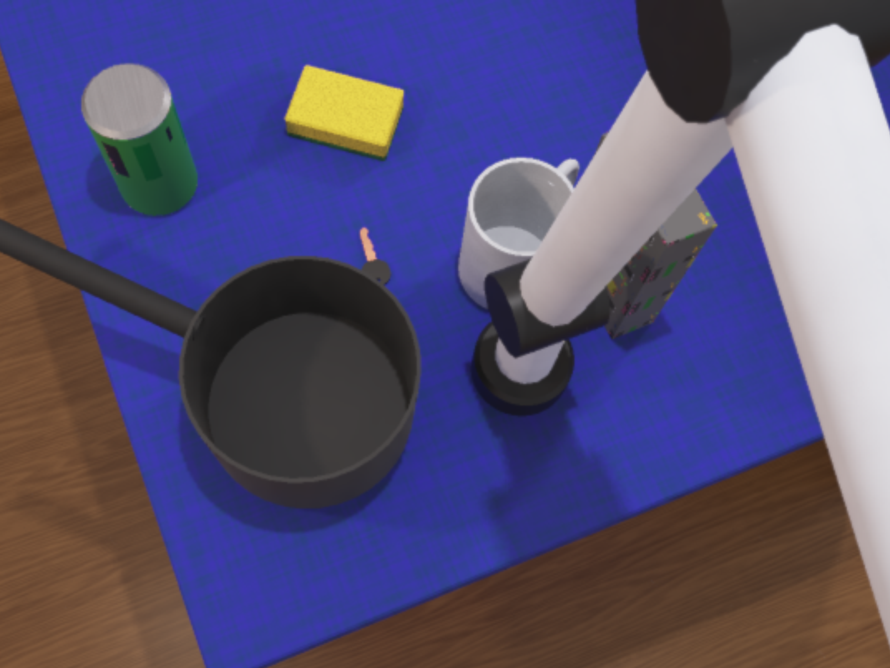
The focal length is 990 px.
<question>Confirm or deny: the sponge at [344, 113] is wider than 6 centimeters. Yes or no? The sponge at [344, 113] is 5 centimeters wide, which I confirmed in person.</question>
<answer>no</answer>
